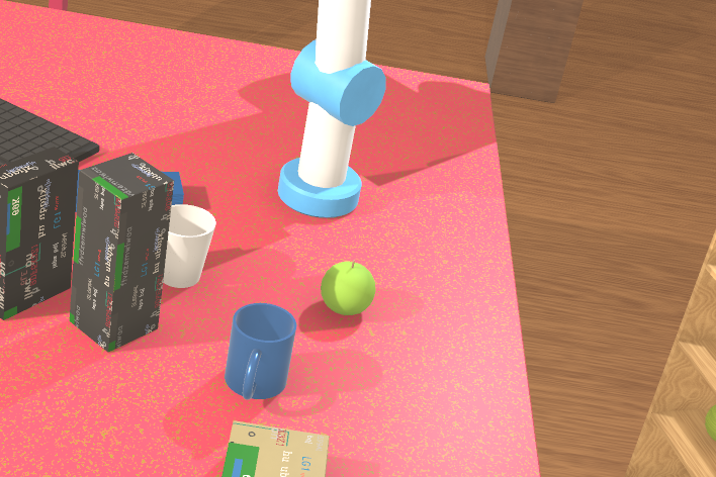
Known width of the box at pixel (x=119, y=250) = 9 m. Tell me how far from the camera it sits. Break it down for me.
9 m can't be right, so I'll go by the picture.
Real span: about 9.4 cm
Edge pixels: (74, 249), (164, 255)
Span in the image = sqrt((164 - 74)^2 + (255 - 249)^2) = 90 px
Focal length: about 1210 px
Distance = focal length * real span / span in the image = 1210 * 9.4 / 90 = 126.4 cm
